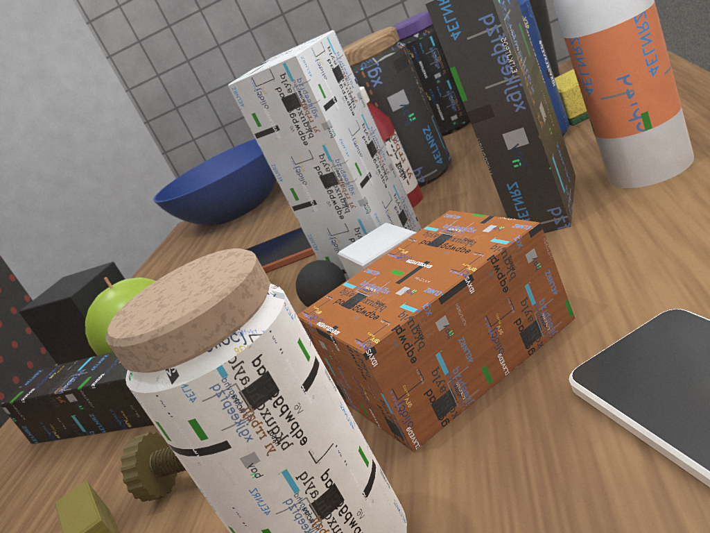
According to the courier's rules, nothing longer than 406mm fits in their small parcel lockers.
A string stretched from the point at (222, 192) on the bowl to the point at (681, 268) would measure 594mm.
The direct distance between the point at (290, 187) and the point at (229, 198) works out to 353mm.
